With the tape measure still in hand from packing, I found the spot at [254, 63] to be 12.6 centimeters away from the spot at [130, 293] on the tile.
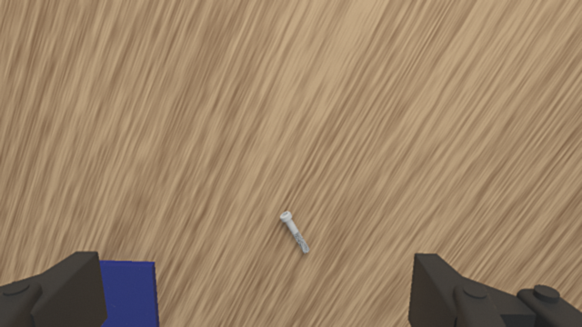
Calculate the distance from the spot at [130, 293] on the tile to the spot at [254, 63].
Straight line: 12.6 centimeters.
